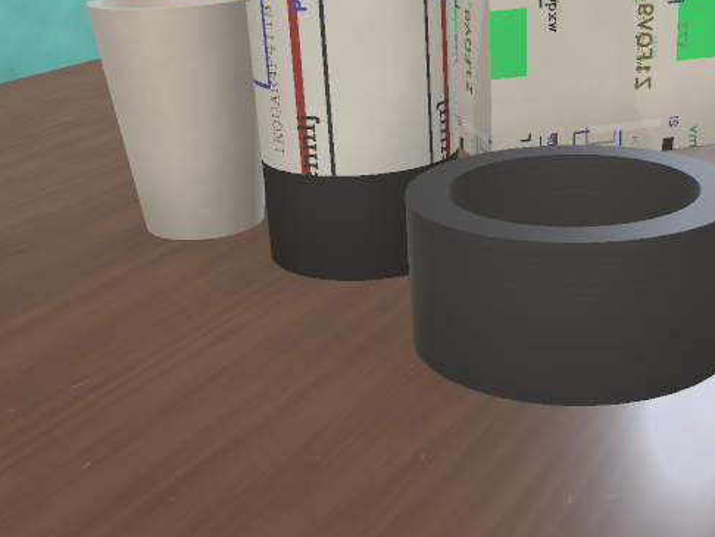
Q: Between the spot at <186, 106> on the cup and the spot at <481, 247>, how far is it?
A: 7 inches
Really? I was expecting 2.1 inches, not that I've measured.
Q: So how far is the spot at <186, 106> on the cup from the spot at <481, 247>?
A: 7 inches
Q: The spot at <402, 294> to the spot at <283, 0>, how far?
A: 4.3 inches
